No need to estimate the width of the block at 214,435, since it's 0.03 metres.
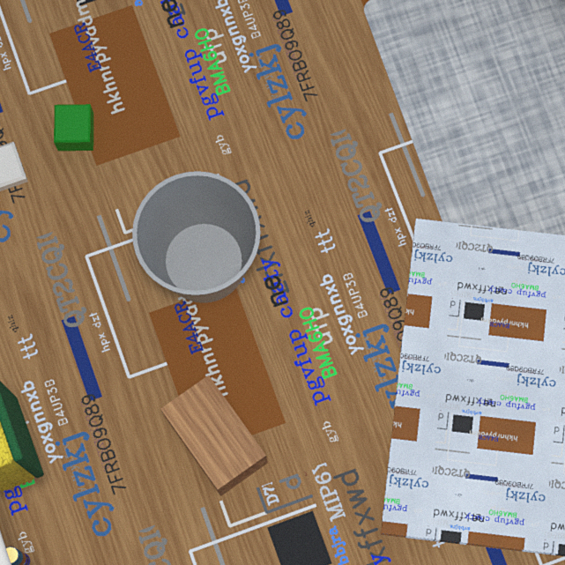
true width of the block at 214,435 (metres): 0.03
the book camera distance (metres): 0.91
